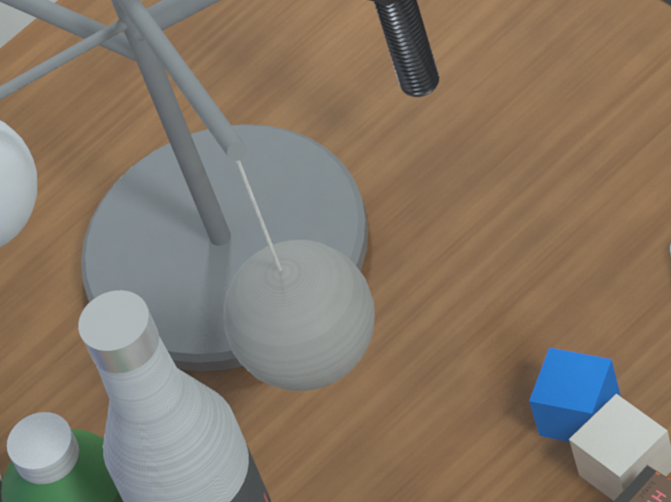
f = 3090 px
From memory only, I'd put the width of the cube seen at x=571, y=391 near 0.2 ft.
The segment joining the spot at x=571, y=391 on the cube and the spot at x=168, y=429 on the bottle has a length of 0.7 ft.
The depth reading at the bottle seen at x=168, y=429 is 4.3 ft.
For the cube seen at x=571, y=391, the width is 0.1 ft.
